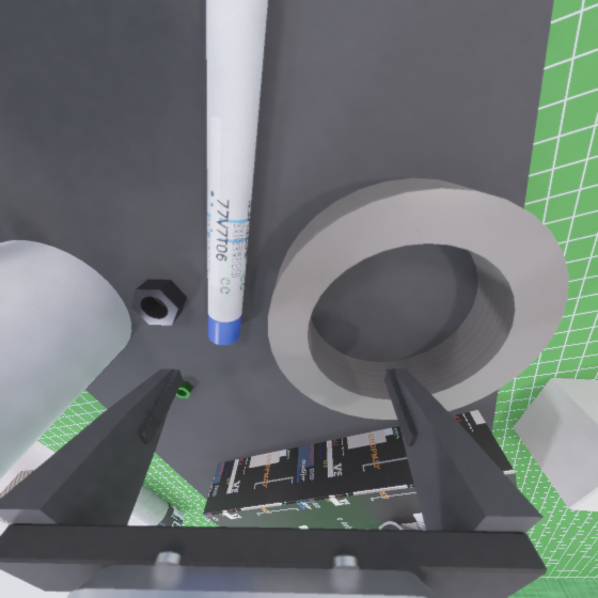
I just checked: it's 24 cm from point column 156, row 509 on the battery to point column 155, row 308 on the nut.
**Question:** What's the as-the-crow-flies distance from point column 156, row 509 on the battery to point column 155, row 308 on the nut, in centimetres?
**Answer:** 24 cm.

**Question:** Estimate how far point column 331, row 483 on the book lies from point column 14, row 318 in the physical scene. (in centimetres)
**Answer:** About 17.8 cm.

